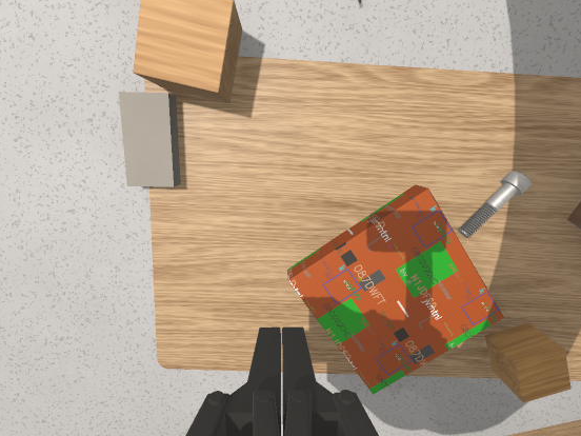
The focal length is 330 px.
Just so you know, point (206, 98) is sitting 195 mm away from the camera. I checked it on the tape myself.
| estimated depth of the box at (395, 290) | 205 mm |
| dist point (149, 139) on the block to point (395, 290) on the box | 172 mm |
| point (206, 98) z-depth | 195 mm |
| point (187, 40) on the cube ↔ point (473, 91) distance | 165 mm |
